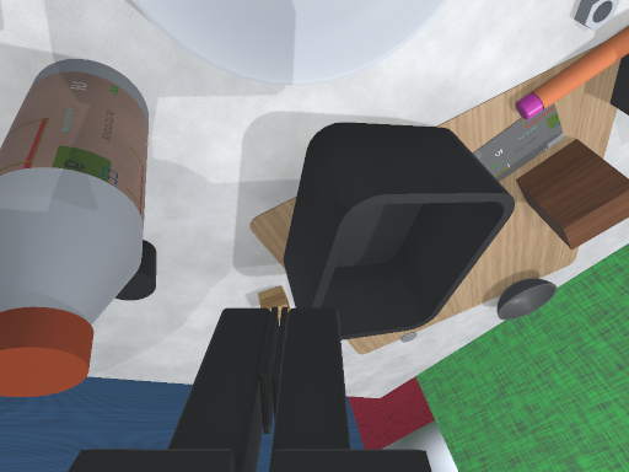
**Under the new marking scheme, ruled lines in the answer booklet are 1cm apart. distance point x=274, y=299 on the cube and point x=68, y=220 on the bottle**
25.2cm

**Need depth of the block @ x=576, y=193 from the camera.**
31.3cm

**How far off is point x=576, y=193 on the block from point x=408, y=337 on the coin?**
29.7cm

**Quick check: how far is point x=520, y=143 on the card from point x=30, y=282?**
33.7cm

